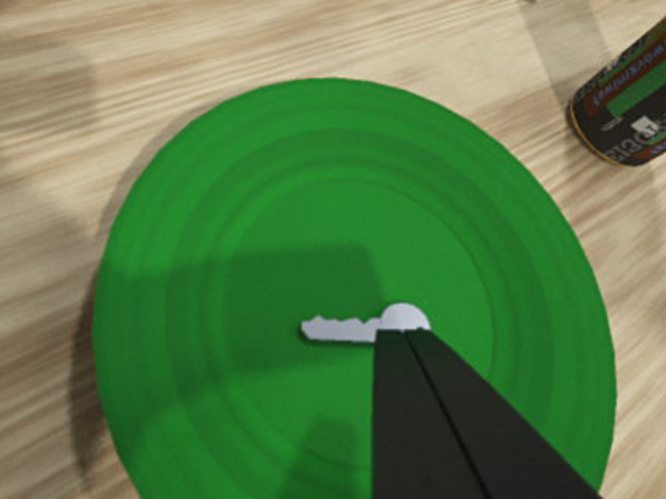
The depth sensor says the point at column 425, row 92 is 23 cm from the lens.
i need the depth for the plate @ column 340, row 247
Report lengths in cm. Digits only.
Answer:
18.4
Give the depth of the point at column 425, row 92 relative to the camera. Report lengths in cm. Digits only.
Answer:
23
